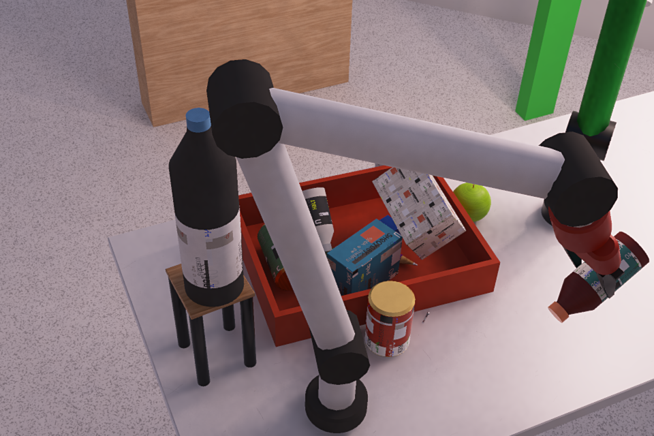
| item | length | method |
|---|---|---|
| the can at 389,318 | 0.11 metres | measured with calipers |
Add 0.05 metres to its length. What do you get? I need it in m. 0.16 metres.
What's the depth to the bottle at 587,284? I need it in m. 1.049 metres.
